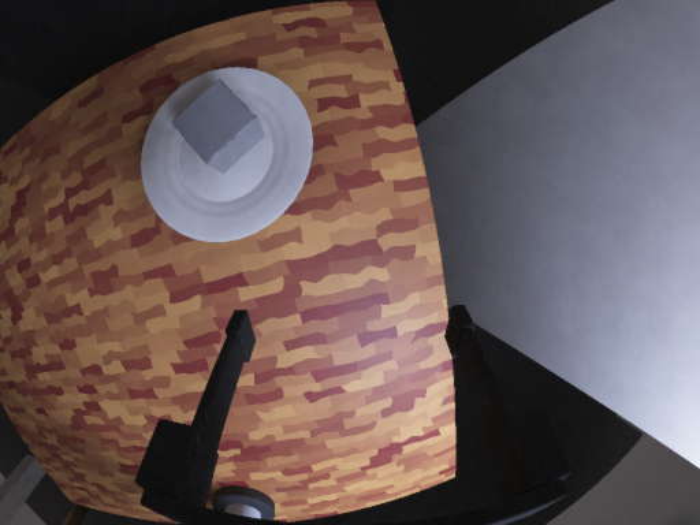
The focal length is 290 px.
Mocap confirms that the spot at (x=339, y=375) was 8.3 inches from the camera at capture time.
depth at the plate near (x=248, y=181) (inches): 6.9
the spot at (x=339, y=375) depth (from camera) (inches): 8.3
